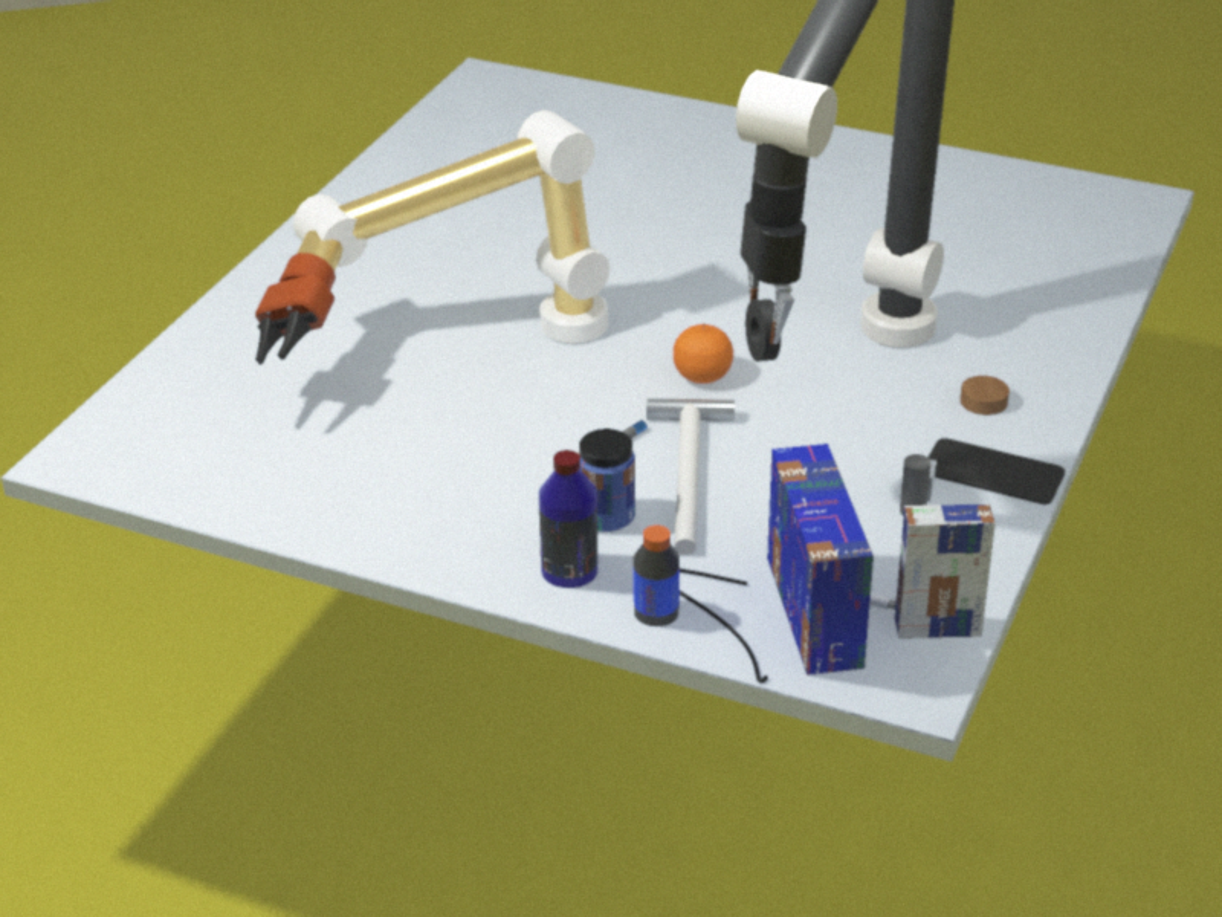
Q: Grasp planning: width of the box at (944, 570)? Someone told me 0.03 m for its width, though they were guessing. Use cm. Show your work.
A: Distance from the camera ≈ 227.3 cm
Endpoints: (898, 567), (988, 575)
Apparent size = sqrt((988 - 898)^2 + (575 - 567)^2) = 90 px
Focal length ≈ 2130 px
True size = distance from the camera * apparent size / focal length = 227.3 * 90 / 2130 = 9.6 cm
